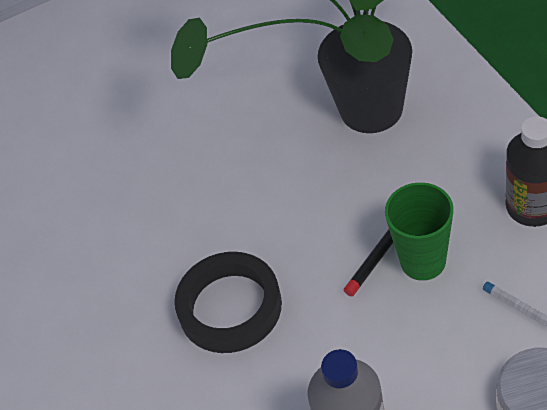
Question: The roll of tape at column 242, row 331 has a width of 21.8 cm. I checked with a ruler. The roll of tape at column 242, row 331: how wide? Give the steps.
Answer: True span = 21.8 cm, as given
So the width is 21.8 cm.
